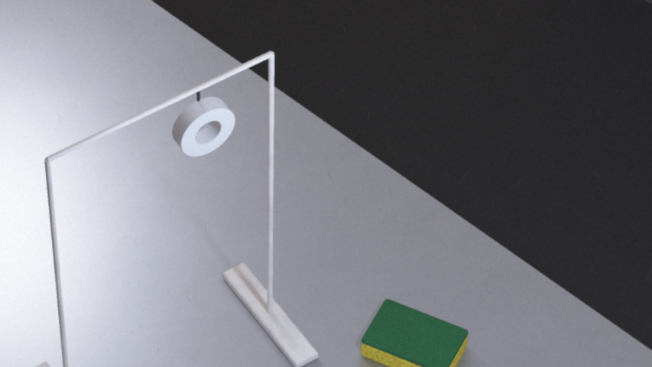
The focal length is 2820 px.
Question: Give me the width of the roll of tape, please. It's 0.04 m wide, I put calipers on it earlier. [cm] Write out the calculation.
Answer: True size ≈ 4.0 cm (as stated)
Answer: 4.0 cm
